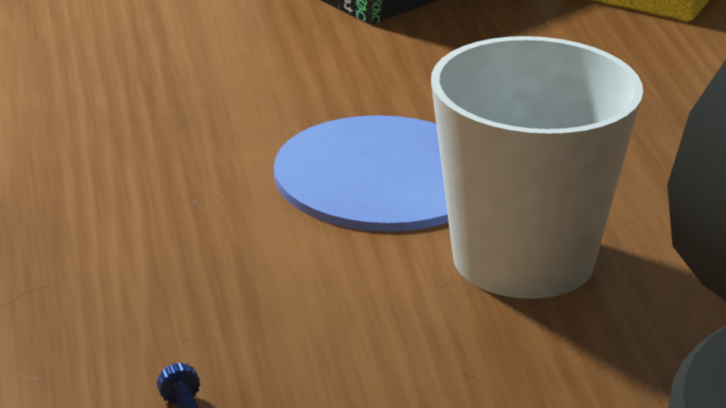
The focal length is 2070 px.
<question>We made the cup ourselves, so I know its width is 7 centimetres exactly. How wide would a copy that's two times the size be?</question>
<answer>14 centimetres</answer>
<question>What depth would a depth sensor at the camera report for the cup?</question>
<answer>76.5 centimetres</answer>
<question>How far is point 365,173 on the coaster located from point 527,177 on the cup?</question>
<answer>12.6 centimetres</answer>
